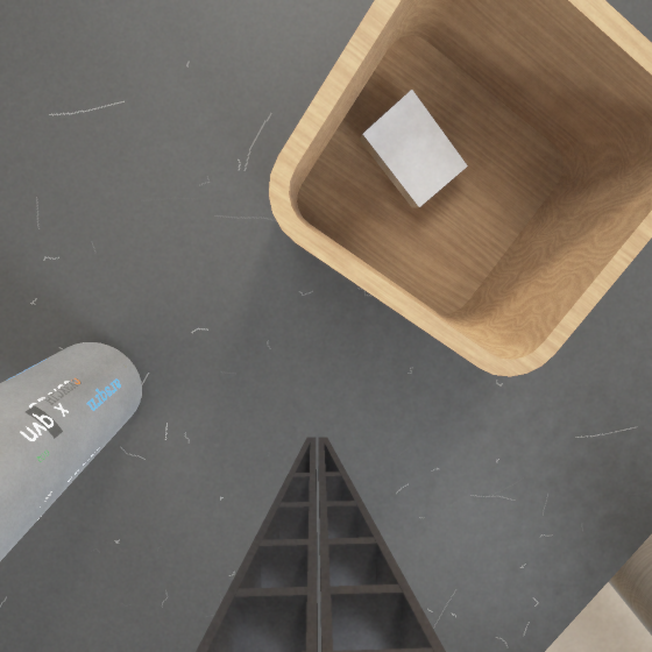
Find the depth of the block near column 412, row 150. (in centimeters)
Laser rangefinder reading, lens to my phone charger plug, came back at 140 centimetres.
Around 21.2 centimetres.
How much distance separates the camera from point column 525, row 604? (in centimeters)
Around 30.5 centimetres.
